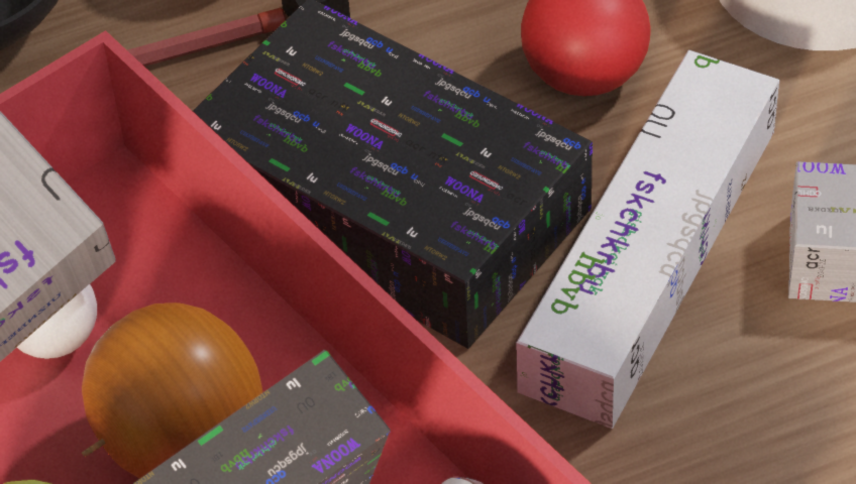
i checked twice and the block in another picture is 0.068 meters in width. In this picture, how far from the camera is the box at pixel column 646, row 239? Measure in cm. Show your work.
Real size: about 5.7 cm
Edges: (595, 207), (701, 265)
Apparent size = sqrt((701 - 595)^2 + (265 - 207)^2) = 121 px
Focal length: about 2480 px
Distance = focal length * real size / apparent size = 2480 * 5.7 / 121 = 116.8 cm
